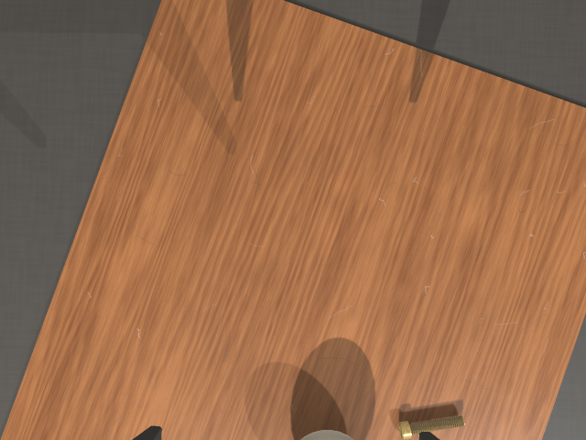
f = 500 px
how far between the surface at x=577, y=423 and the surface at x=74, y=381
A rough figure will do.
Just about 24 cm.
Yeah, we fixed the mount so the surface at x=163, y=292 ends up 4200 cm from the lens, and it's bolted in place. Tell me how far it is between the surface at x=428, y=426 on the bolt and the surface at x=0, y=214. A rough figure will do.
I get 23 cm.
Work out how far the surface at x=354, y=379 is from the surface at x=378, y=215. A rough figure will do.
Approximately 8 cm.
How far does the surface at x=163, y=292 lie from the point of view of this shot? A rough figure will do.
That 4200 cm doesn't fit this picture. I'd estimate 24 cm.
